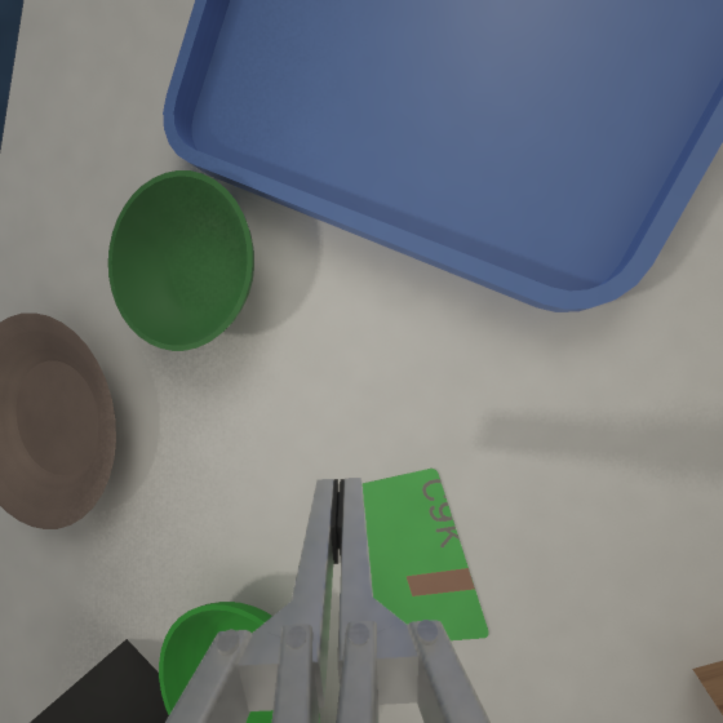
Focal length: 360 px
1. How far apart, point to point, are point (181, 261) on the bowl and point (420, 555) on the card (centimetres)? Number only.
21.1
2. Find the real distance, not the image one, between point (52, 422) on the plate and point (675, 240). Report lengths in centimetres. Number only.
37.1
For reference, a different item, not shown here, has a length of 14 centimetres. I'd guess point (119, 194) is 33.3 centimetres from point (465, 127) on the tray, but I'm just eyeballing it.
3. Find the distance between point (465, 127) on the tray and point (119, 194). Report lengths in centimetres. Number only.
21.2
